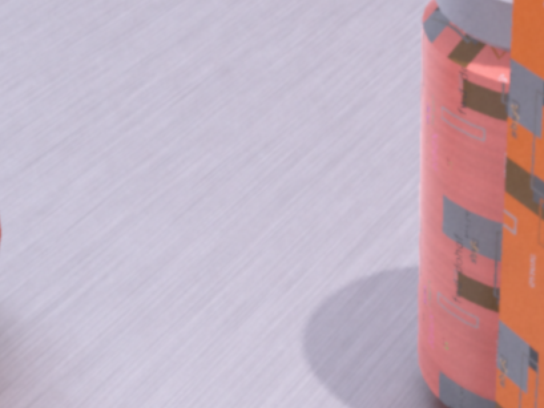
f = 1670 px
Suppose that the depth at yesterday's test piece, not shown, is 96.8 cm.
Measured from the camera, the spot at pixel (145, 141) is 56.7 cm away.
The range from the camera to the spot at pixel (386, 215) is 52.1 cm.
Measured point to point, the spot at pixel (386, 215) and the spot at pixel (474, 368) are 11.5 cm apart.
